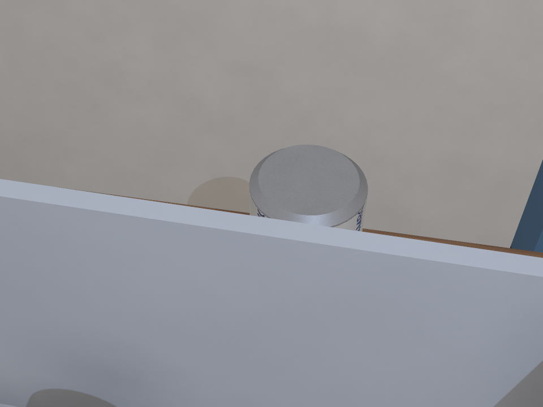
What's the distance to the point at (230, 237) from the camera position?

26 cm

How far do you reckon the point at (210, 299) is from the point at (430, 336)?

8.6 cm

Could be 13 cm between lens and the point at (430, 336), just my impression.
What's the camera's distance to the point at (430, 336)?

28 cm

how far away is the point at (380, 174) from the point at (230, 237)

48.3 cm

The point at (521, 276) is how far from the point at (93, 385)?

21.4 cm

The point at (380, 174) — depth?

72.6 cm

